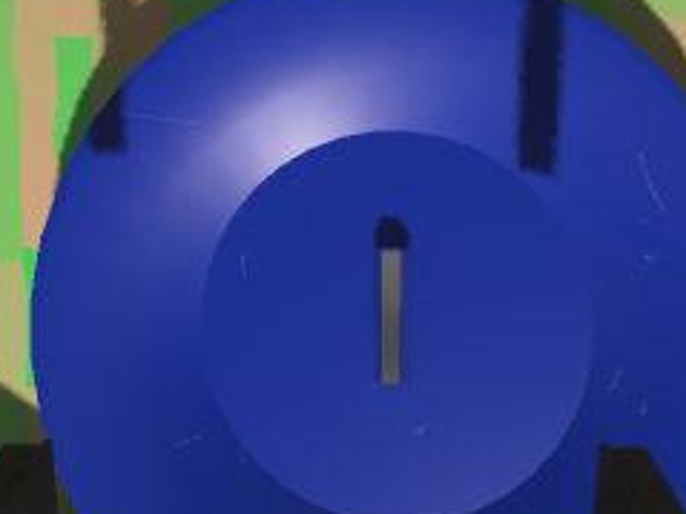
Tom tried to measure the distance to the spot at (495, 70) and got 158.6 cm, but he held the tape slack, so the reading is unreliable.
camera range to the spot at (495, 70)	17.9 cm
